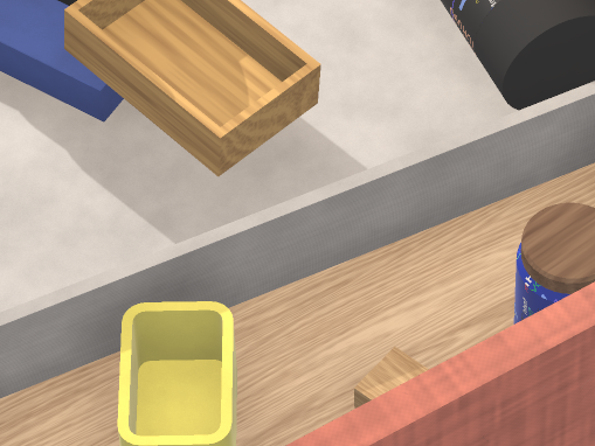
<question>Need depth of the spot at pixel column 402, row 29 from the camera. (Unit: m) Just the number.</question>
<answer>2.27</answer>
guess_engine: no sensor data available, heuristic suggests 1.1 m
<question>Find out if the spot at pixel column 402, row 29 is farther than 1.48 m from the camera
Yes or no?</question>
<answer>yes</answer>
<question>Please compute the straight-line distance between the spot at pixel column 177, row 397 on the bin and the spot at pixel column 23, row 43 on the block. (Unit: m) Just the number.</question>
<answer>0.28</answer>
